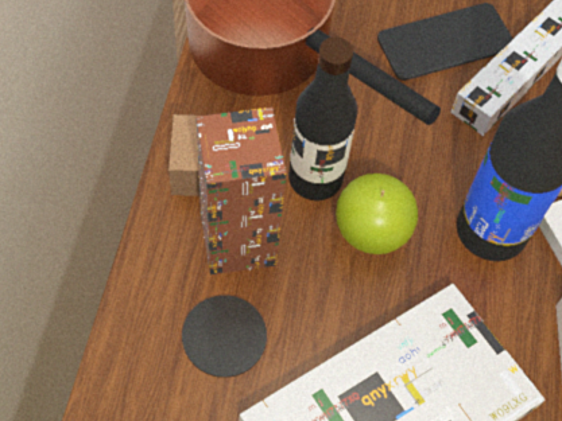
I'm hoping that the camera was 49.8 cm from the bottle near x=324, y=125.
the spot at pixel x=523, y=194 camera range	89.3 cm
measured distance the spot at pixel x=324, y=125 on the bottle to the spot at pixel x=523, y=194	19.3 cm
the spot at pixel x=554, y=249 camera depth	102.6 cm
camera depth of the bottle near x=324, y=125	91.5 cm
